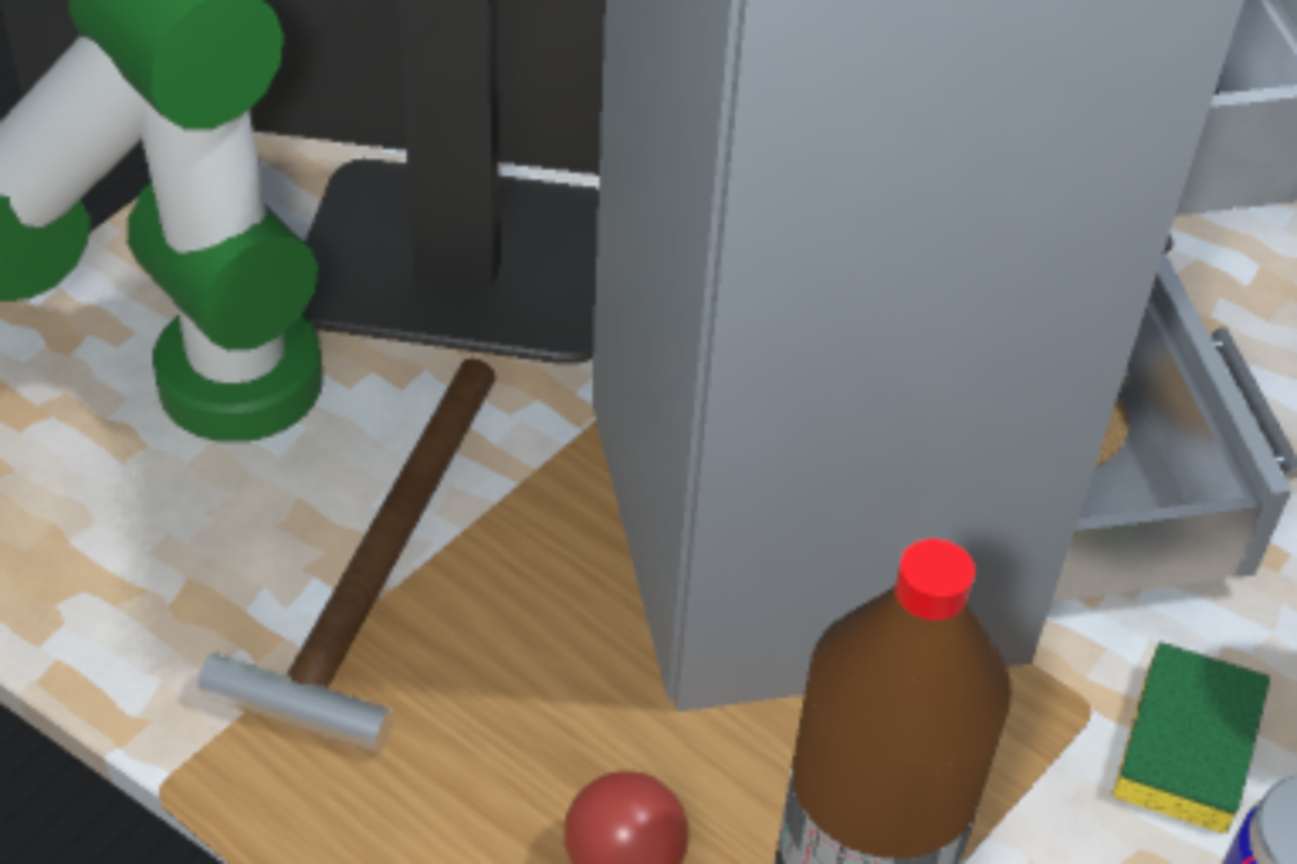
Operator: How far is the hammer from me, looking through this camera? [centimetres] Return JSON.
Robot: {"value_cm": 120.4}
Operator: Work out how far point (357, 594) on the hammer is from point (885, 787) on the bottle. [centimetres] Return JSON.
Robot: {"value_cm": 40.5}
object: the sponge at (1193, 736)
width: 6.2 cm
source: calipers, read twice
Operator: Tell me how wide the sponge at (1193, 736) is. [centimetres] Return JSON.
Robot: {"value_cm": 6.2}
